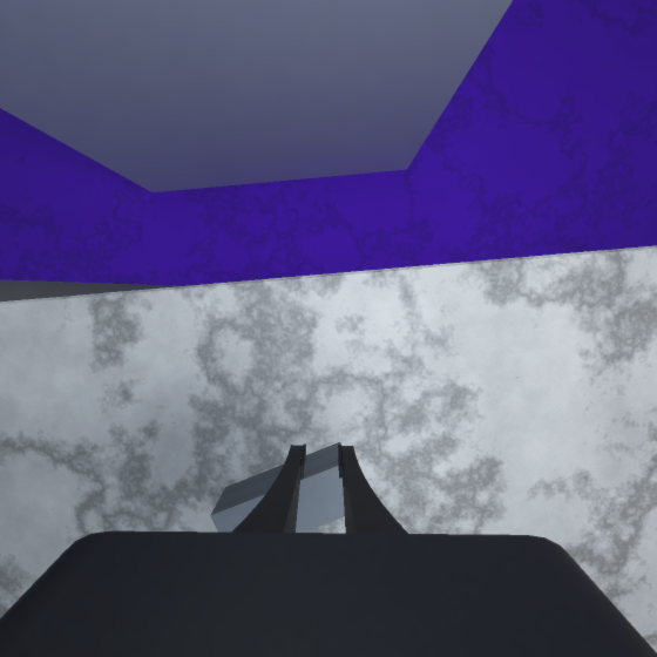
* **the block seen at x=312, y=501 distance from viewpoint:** 214 millimetres
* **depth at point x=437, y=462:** 243 millimetres
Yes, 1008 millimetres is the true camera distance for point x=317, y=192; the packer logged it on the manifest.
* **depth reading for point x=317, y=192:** 1008 millimetres
